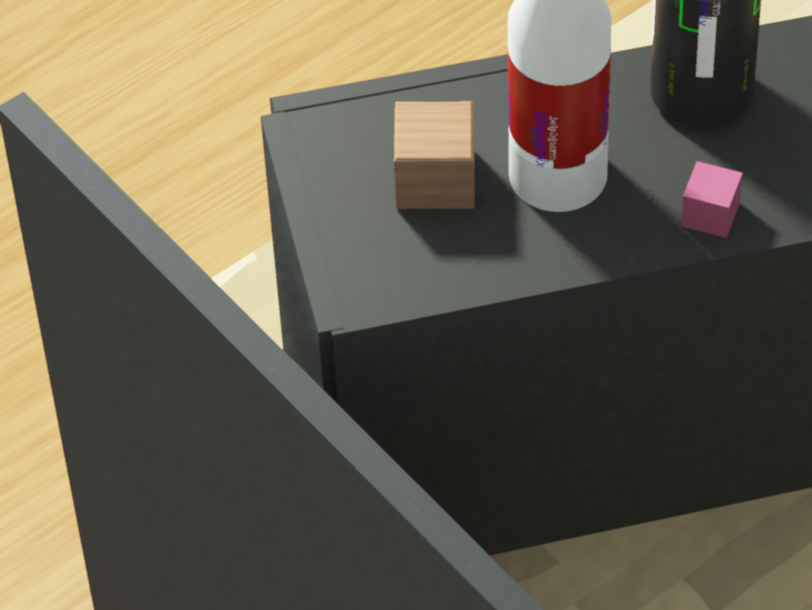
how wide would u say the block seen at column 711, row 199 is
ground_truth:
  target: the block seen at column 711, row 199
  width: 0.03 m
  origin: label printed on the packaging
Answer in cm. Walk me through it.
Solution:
Physical span = 3.0 cm (from the question)
There's nothing to calculate: the width is 3.0 cm.
